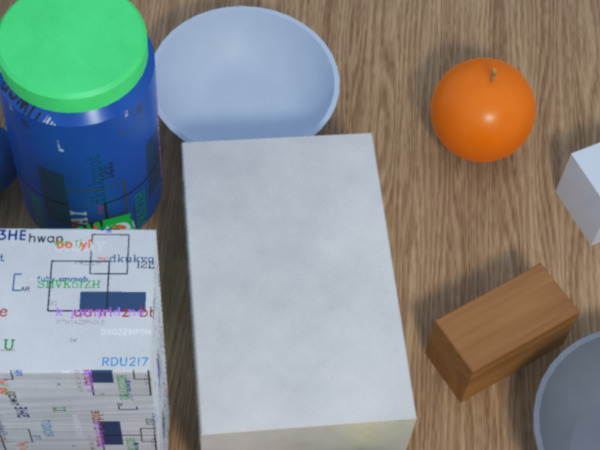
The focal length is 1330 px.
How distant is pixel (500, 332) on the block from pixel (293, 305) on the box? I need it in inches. In the real scene, pixel (293, 305) on the box and pixel (500, 332) on the block are separated by 4.4 inches, point to point.
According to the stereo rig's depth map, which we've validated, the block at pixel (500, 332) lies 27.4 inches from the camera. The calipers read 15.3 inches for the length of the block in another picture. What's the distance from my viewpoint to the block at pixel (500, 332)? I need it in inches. The block at pixel (500, 332) sits 27.4 inches from the camera.
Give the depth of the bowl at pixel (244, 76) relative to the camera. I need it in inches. In camera coordinates, the bowl at pixel (244, 76) has a depth of 32.2 inches.
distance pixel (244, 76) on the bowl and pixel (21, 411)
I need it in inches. The vector from pixel (244, 76) on the bowl to pixel (21, 411) has a length of 13.2 inches.
